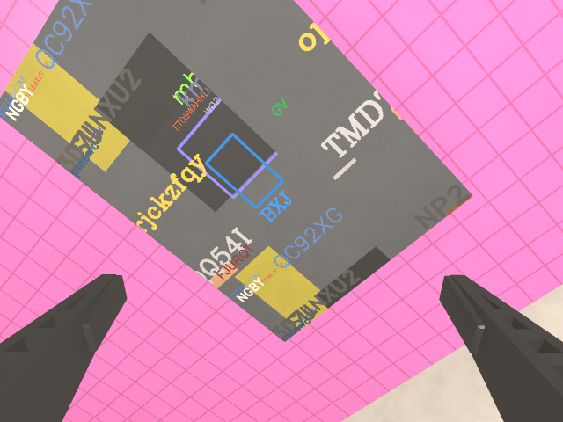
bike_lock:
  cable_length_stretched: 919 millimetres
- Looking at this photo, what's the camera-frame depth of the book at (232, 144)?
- The depth of the book at (232, 144) is 203 millimetres.
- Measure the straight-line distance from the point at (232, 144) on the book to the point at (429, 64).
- Going straight from the point at (232, 144) on the book to the point at (429, 64) covers 115 millimetres.
